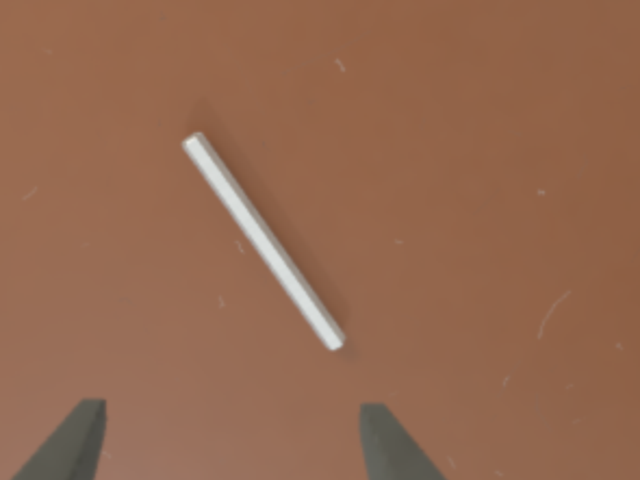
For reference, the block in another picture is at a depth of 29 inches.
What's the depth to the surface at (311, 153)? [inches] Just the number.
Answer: 8
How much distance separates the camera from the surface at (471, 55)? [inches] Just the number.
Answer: 7.8
